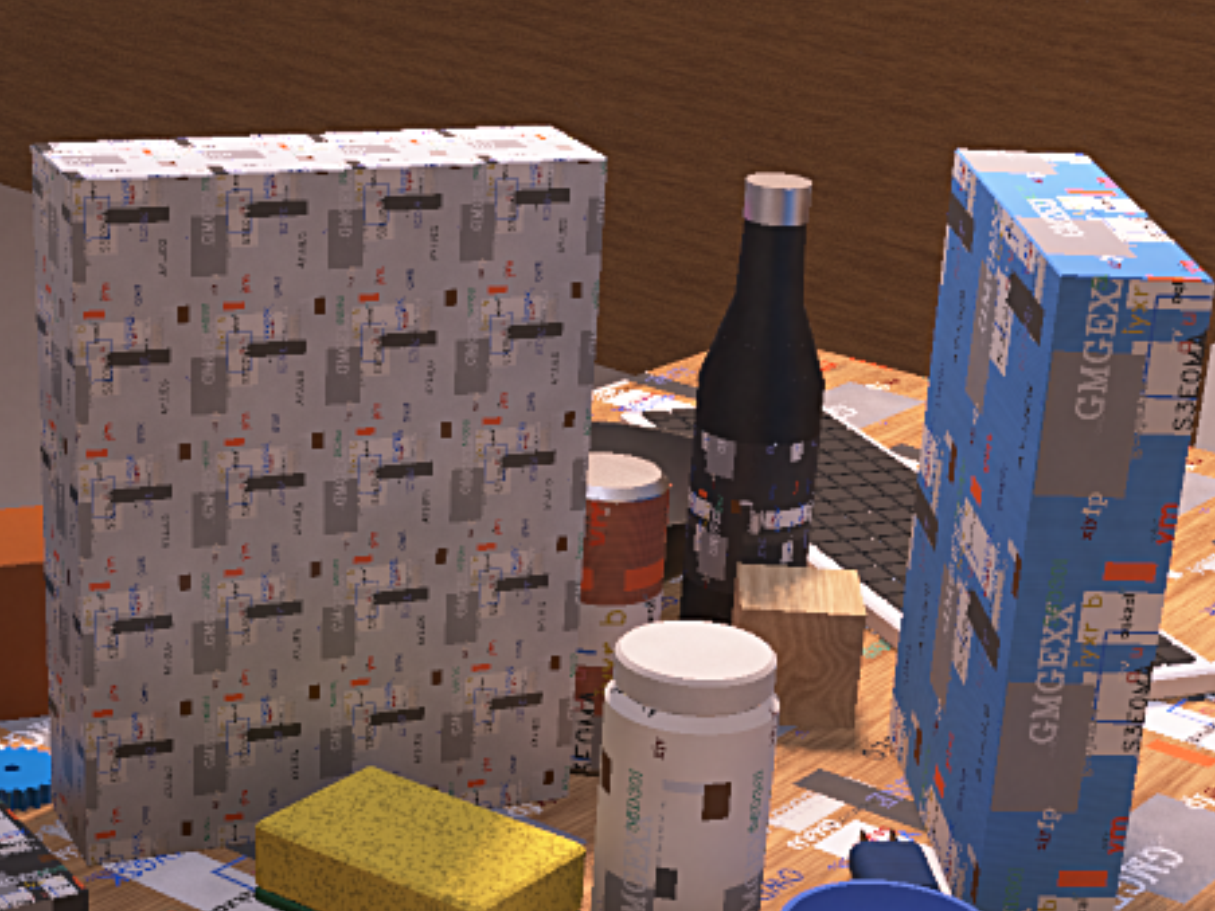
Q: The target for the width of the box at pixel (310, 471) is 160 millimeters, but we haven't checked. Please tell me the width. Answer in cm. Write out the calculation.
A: Distance: about 108.0 cm
Edges: (45, 503), (585, 486)
Size in pixels = sqrt((585 - 45)^2 + (503 - 486)^2) = 540 px
Focal length: about 2720 px
Actual size = distance * size in pixels / focal length = 108.0 * 540 / 2720 = 21.4 cm
